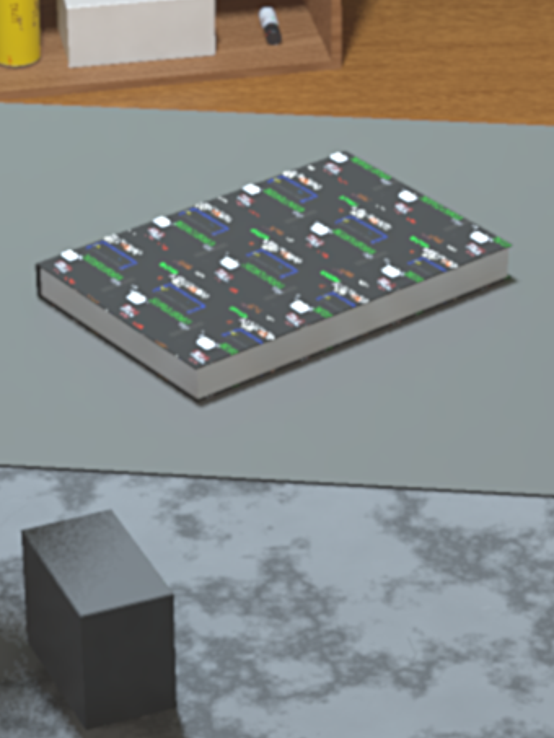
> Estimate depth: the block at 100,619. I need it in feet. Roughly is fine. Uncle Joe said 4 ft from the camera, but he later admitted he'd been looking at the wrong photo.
About 6 ft.
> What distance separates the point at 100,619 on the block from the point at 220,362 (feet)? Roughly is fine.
About 1 ft.
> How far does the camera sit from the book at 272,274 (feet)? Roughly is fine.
About 7 ft.
